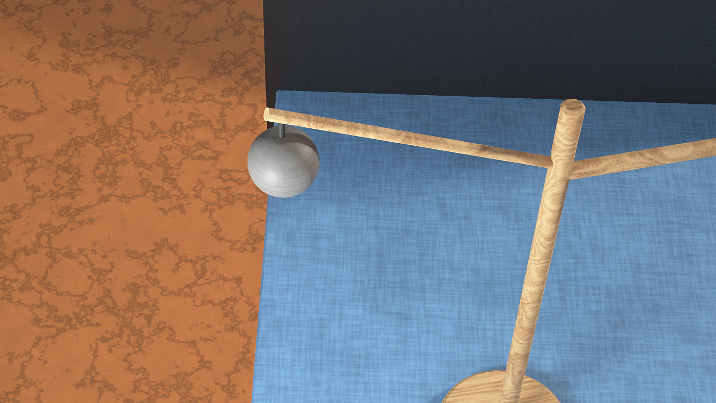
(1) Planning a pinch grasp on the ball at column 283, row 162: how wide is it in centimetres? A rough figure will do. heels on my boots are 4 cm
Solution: around 4 cm
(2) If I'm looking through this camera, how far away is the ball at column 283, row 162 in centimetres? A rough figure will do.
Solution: around 70 cm
